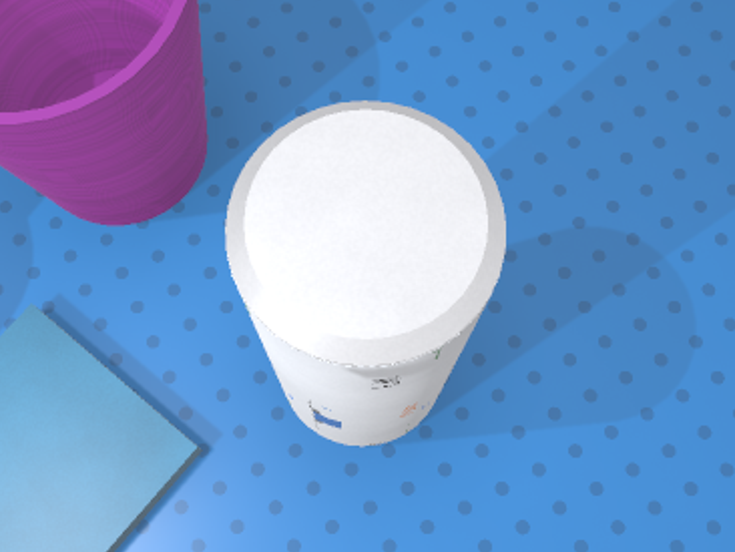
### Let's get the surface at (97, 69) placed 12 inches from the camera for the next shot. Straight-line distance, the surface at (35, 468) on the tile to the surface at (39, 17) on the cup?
About 5.6 inches

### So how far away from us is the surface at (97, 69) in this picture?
About 12.5 inches

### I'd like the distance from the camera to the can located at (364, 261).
About 6.4 inches

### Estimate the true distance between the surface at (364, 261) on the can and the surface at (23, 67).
About 7.3 inches

